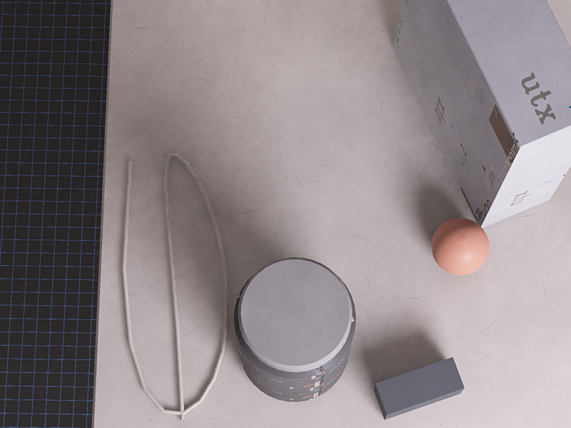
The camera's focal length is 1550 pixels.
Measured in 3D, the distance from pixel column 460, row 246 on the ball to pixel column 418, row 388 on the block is 108 millimetres.
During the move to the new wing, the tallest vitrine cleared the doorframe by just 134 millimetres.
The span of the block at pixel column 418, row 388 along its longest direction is 62 millimetres.
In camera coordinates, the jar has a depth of 1016 millimetres.
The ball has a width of 42 millimetres.
